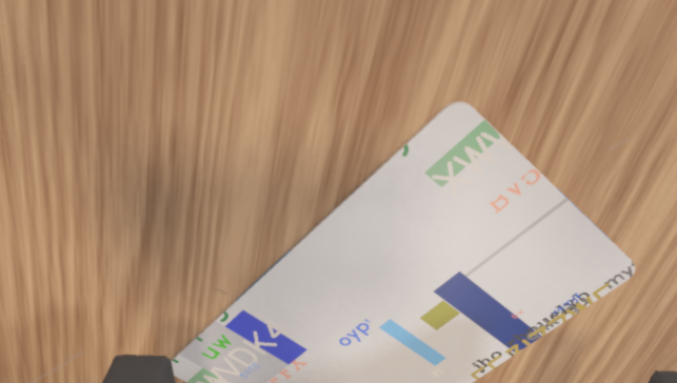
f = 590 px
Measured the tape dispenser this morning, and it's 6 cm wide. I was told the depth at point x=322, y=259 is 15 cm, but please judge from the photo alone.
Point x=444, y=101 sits 10 cm from the camera.
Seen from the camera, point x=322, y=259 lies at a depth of 11 cm.
